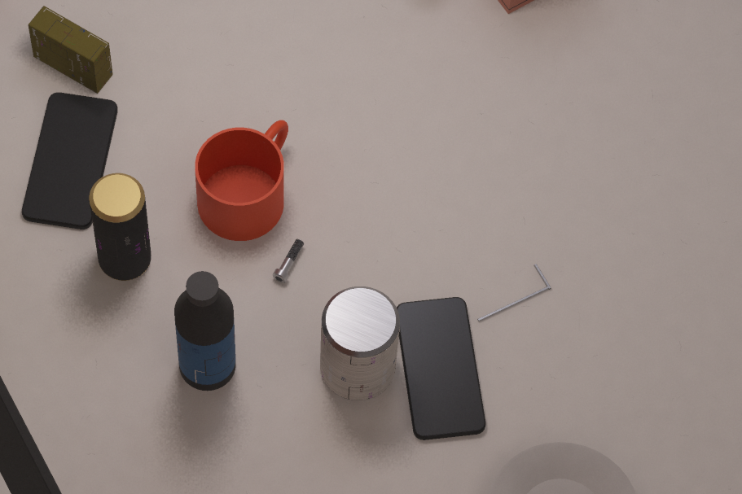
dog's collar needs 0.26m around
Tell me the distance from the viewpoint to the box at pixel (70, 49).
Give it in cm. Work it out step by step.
Actual span ≈ 9.9 cm
Edges: (28, 24), (111, 73)
Apparent span = √((111 − 28)² + (73 − 24)²) = 96 px
Focal length ≈ 2500 px
Depth = focal length × actual span ÷ apparent span = 2500 × 9.9 ÷ 96 = 257.8 cm
